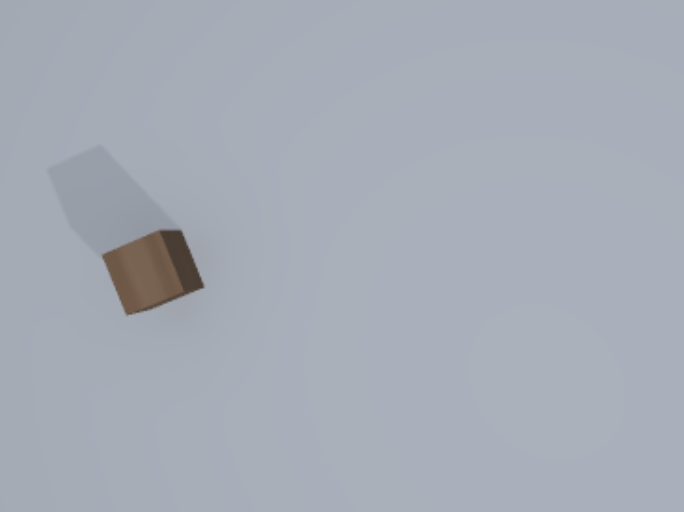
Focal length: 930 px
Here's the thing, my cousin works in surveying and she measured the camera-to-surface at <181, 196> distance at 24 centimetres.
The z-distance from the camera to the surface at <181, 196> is 24 centimetres.
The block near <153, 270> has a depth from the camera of 23 centimetres.
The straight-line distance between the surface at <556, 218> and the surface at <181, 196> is 9 centimetres.
